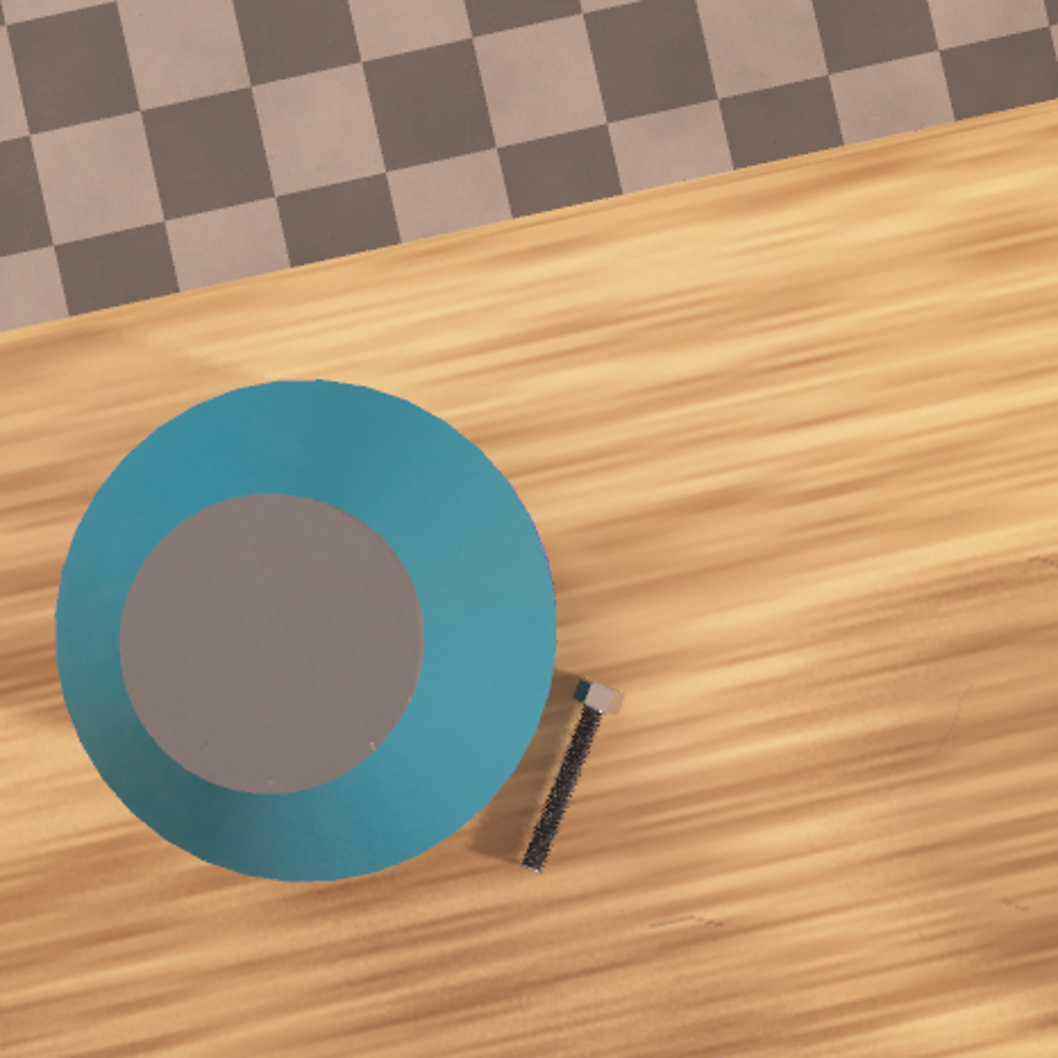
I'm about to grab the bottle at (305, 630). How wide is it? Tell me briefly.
Maybe 0.057 m.
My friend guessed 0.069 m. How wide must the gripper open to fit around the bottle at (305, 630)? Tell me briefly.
Maybe 0.057 m.
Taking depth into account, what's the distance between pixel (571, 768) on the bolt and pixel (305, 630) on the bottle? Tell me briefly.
The distance is about 0.158 m.
